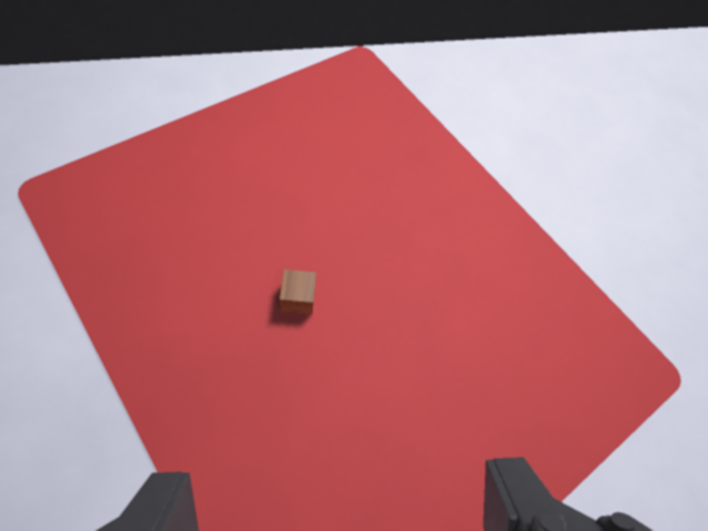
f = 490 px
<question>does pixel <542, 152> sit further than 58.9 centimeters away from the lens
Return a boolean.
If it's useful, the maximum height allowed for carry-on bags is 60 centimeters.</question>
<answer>false</answer>
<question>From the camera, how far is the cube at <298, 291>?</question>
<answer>35.9 centimeters</answer>
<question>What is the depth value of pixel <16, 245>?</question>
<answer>38 centimeters</answer>
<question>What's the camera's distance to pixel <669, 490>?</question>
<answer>34.7 centimeters</answer>
